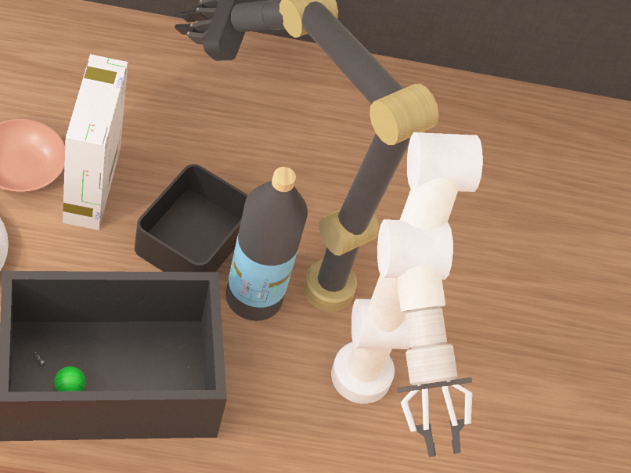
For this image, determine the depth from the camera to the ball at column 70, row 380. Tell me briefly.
Around 1.96 metres.

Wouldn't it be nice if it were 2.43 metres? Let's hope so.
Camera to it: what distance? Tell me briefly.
Approximately 1.96 metres.

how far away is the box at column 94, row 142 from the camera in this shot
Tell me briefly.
Roughly 1.98 metres from the viewpoint.

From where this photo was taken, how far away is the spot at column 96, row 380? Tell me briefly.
It's about 2.01 metres away.

